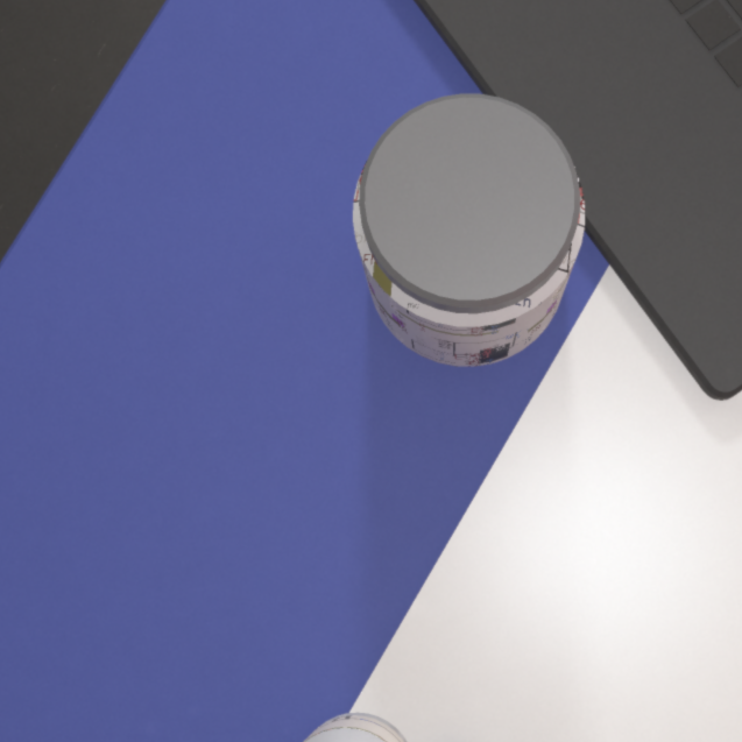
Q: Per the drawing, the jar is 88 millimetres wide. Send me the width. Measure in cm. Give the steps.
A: True size: about 8.8 cm (your figure)
So the width is 8.8 cm.
